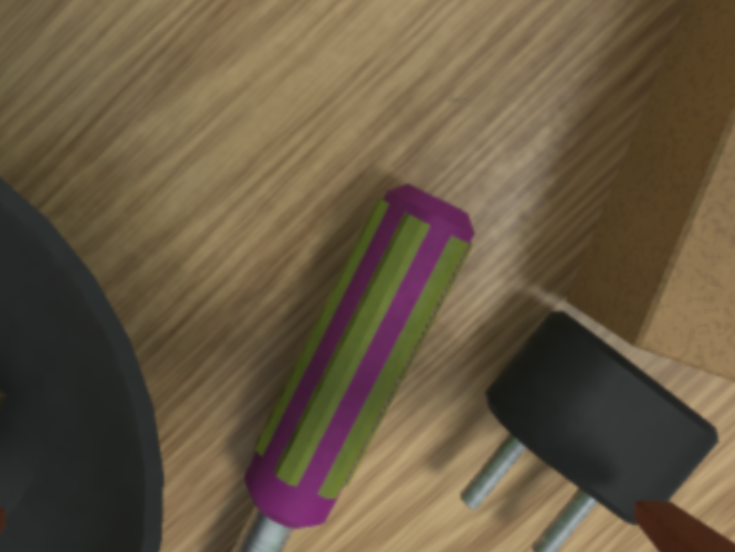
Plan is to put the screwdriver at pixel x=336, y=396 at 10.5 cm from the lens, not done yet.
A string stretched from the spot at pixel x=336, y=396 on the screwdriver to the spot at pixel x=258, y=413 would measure 2.8 cm.
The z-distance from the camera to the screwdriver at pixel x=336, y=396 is 13.5 cm.
